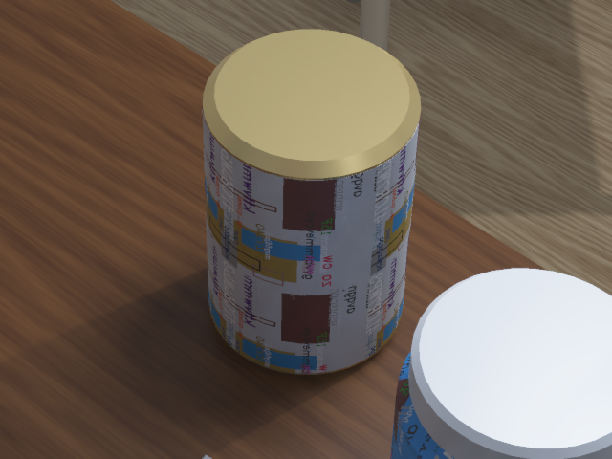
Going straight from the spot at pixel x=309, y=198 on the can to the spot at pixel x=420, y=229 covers 0.13 meters.
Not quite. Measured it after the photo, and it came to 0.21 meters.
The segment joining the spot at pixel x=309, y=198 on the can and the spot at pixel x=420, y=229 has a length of 0.21 meters.
